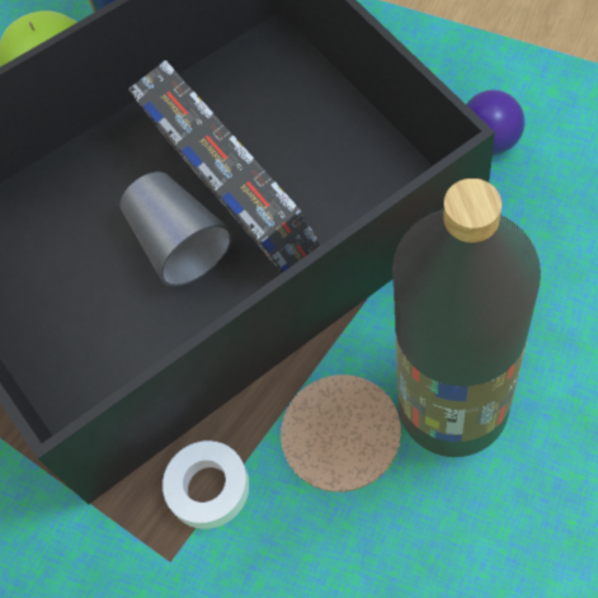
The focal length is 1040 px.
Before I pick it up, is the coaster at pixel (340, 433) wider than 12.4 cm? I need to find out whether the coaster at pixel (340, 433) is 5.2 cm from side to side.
No.

